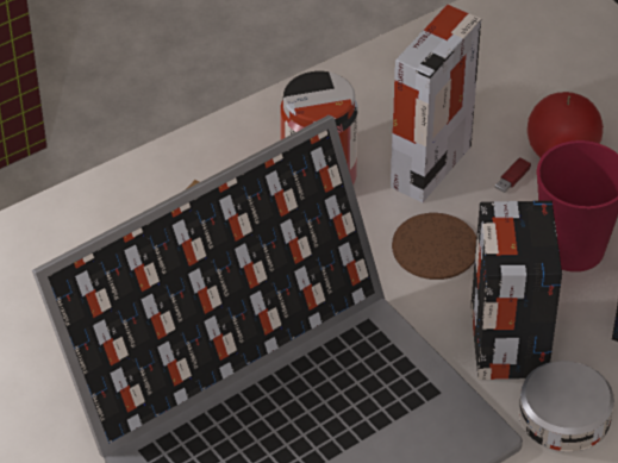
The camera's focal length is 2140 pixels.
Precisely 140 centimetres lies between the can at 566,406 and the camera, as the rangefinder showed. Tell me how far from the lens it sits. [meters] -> The camera is 1.4 metres from the can at 566,406.
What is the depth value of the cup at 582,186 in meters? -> The camera is 1.51 metres from the cup at 582,186.
